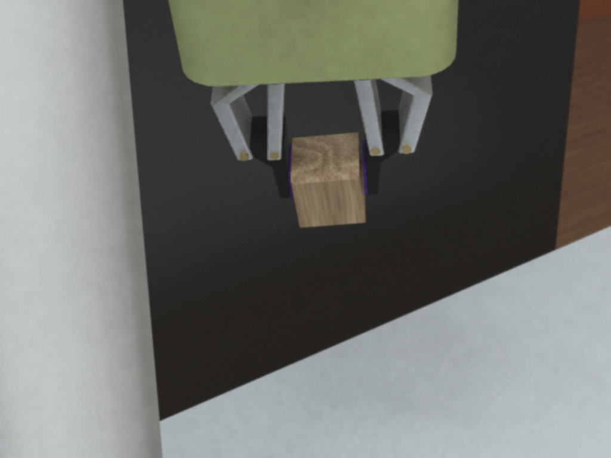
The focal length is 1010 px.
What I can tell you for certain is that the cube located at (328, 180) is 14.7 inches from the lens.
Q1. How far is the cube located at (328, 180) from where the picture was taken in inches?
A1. 14.7

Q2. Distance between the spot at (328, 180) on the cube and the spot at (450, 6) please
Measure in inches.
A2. 3.4

